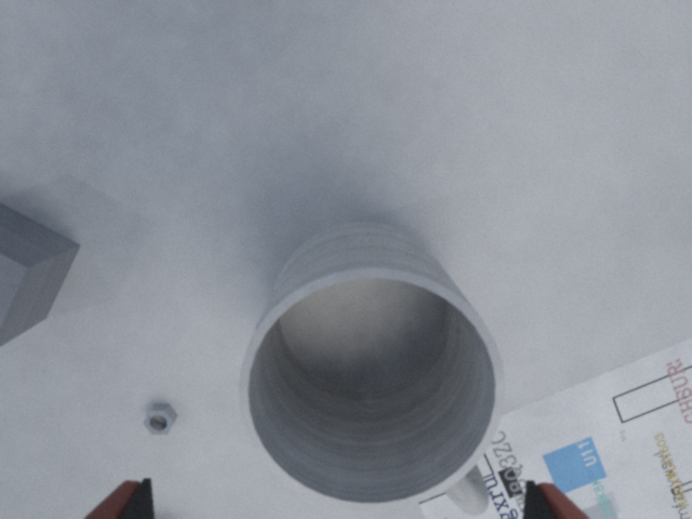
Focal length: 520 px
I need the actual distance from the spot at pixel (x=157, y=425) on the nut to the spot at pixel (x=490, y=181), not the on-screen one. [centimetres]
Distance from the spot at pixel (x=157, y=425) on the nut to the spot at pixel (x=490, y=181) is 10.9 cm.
I'll go with the given 10.9 cm.
